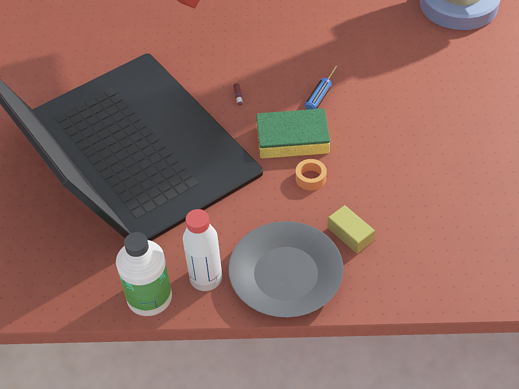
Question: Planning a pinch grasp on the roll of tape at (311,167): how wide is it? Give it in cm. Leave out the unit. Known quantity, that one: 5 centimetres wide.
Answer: 5

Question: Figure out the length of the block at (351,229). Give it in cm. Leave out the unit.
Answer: 7

